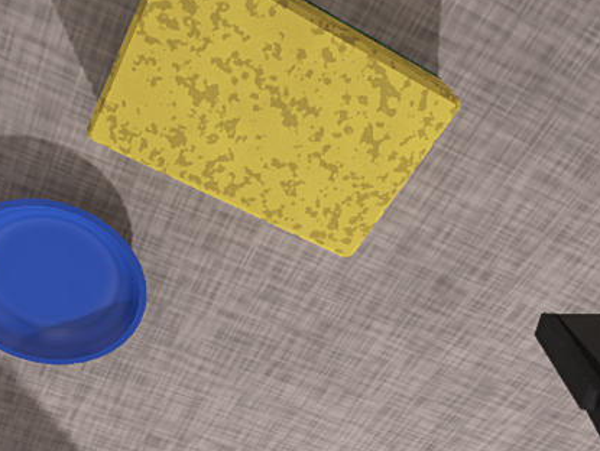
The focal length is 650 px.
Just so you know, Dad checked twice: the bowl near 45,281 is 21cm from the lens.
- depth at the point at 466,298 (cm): 23
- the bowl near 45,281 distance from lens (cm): 21
